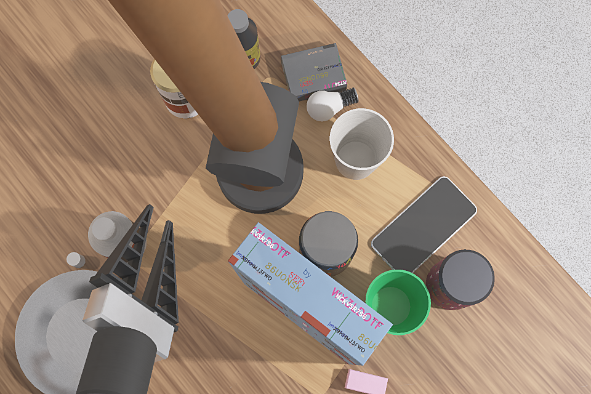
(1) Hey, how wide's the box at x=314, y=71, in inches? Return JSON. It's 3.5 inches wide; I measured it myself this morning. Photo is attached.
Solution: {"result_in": 3.5}
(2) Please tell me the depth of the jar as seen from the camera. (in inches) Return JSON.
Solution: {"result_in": 39}
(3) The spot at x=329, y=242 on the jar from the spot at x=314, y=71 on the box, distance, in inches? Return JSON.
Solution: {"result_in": 11.4}
